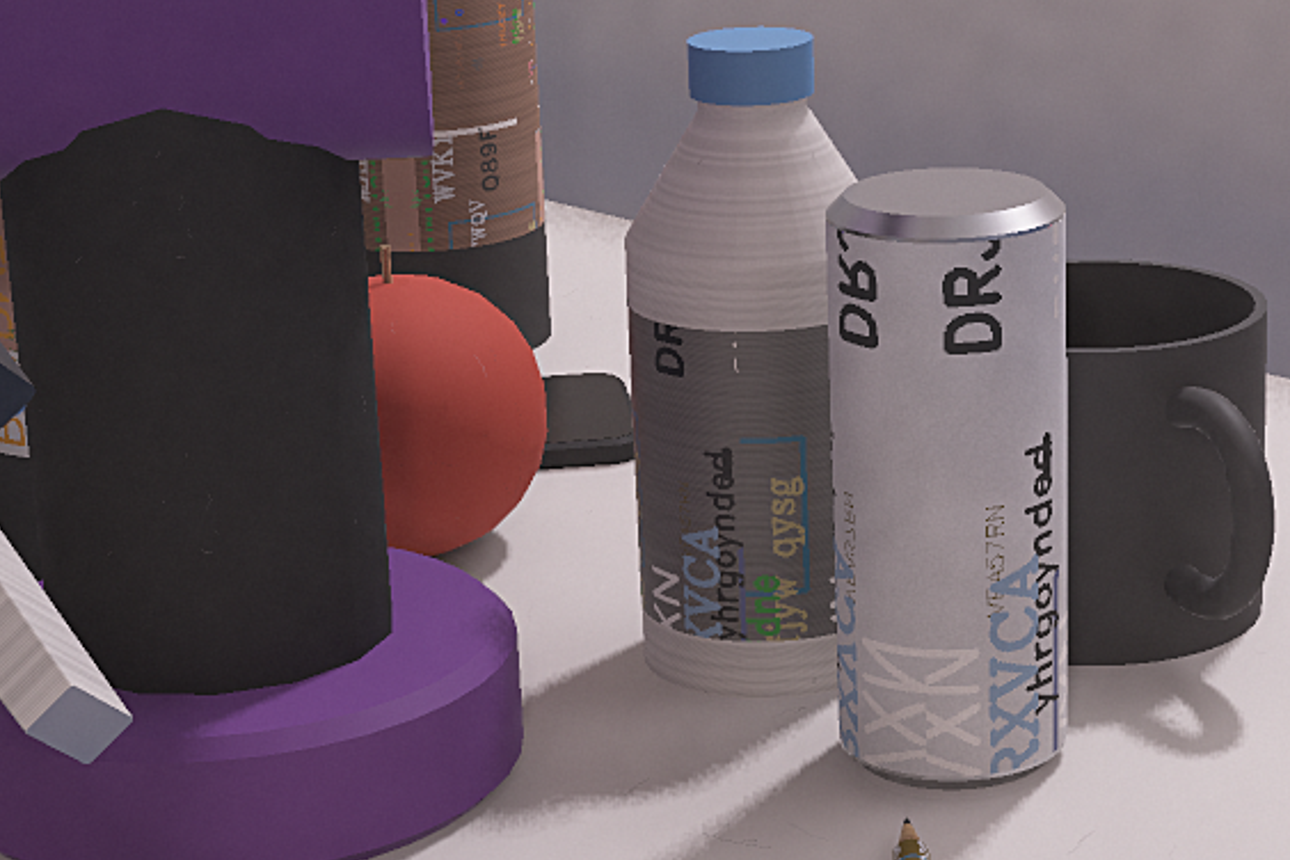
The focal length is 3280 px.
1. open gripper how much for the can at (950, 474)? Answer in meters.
0.051
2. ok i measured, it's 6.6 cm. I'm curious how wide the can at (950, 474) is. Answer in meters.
0.066
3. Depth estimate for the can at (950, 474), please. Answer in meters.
0.923
